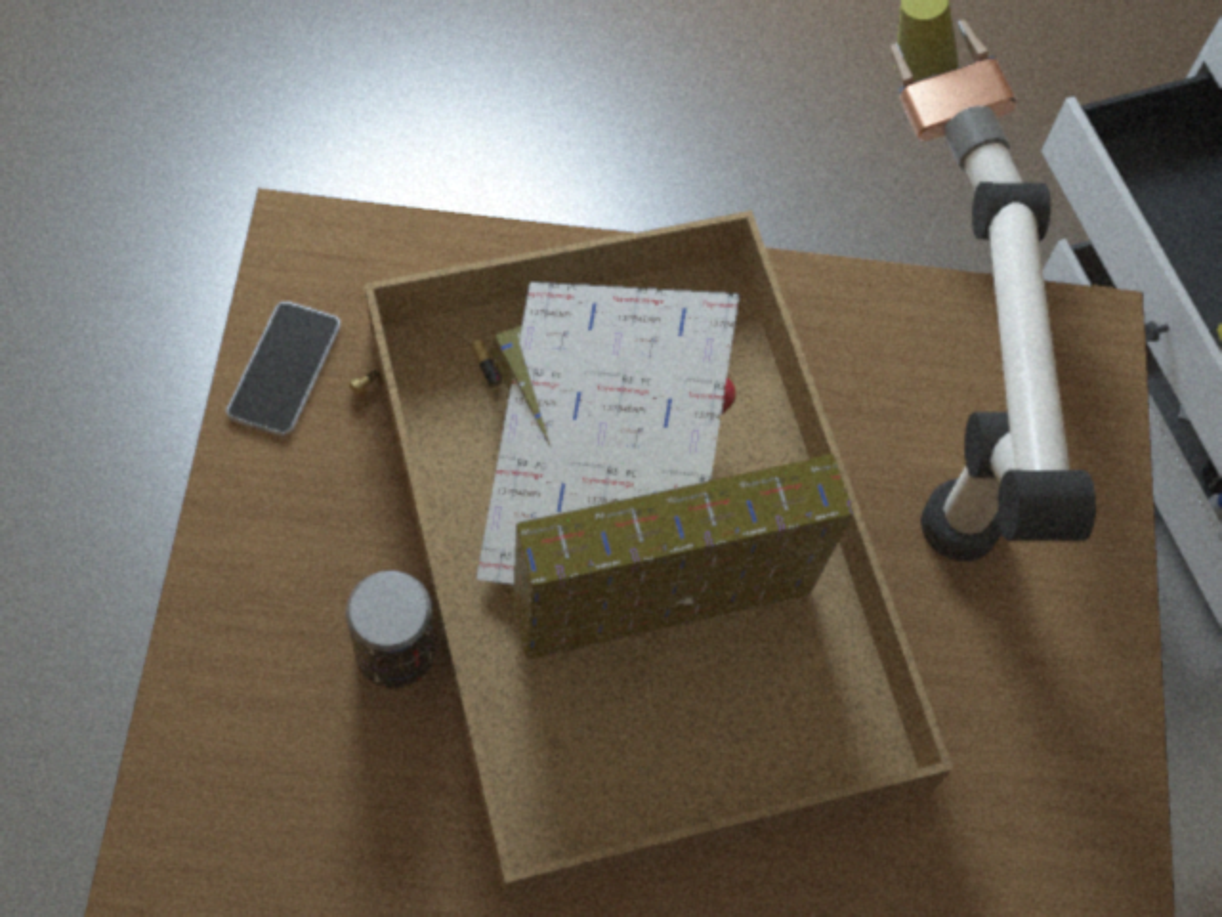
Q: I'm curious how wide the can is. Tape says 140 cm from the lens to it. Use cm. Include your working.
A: Distance from the camera = 140.0 cm (given)
Opposite edges: (350, 634), (431, 625)
Apparent span = √((431 - 350)² + (634 - 625)²) = 81 px
Focal length ≈ 1660 px
Actual span = distance from the camera × apparent span / focal length = 140.0 × 81 / 1660 = 6.8 cm
